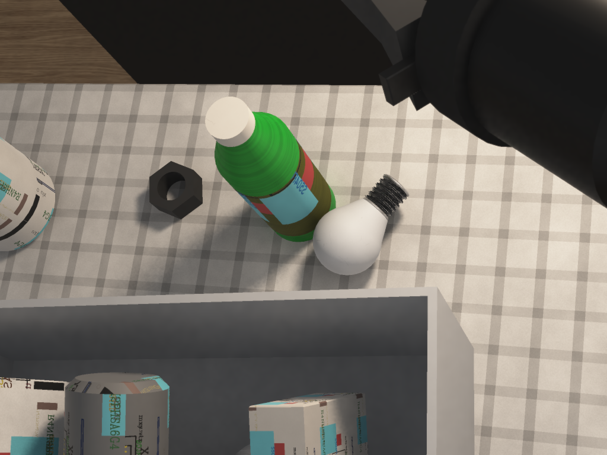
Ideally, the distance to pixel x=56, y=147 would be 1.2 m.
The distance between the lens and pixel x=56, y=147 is 0.93 m.
